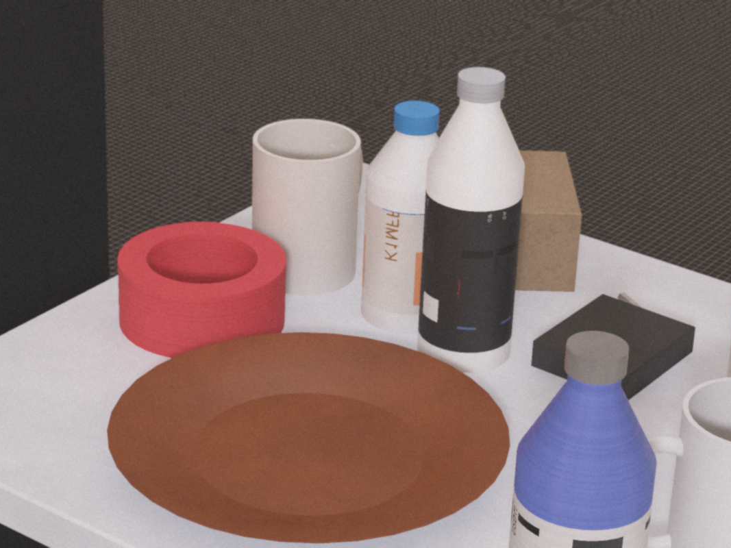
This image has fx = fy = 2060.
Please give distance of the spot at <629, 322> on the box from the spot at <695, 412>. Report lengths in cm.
25.8

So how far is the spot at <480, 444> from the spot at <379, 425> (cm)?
7.4

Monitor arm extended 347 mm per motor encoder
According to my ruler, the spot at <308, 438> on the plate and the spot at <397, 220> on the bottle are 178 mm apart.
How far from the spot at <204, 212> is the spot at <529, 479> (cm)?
212.1

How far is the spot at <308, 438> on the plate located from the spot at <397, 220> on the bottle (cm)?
17.8

